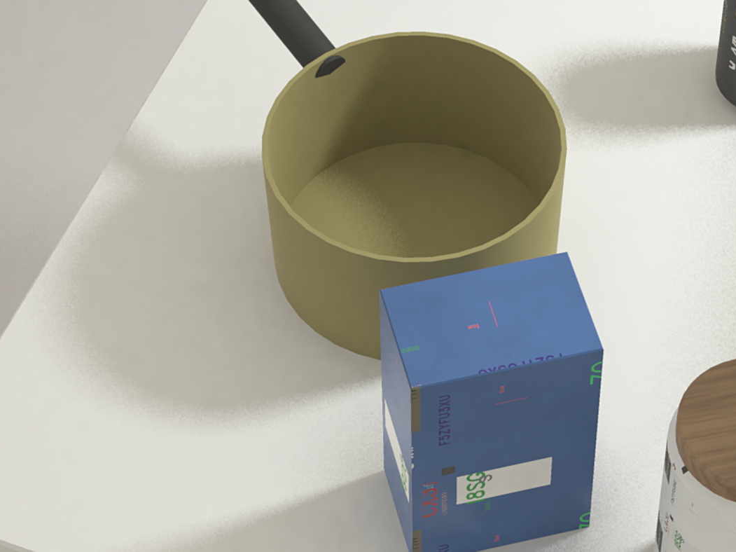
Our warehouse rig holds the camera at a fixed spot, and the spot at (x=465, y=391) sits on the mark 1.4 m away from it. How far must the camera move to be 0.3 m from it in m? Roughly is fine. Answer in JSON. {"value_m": 1.1}
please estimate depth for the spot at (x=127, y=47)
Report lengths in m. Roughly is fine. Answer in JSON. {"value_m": 2.9}
